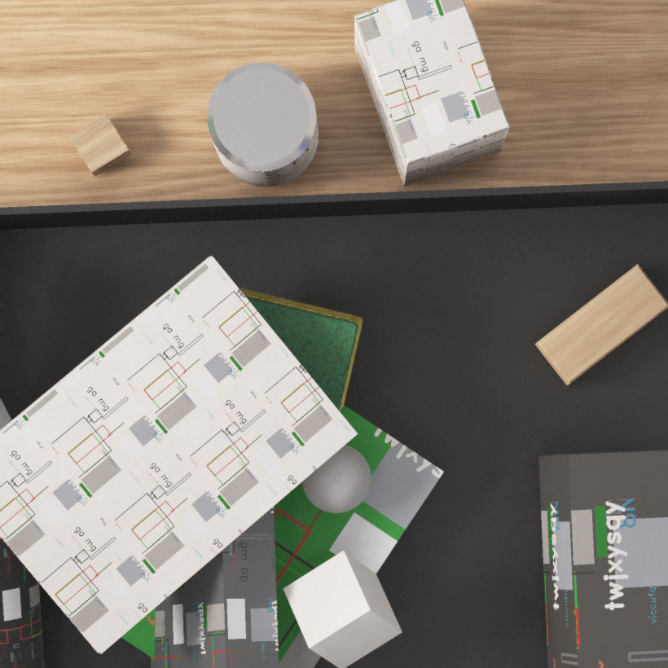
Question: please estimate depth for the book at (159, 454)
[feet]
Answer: about 7.1 feet

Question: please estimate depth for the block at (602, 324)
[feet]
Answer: about 7.4 feet

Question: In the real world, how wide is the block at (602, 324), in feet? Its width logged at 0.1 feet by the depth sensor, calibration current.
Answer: 0.1 feet

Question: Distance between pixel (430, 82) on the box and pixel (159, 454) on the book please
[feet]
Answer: about 0.8 feet

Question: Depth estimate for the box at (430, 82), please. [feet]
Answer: about 6.5 feet

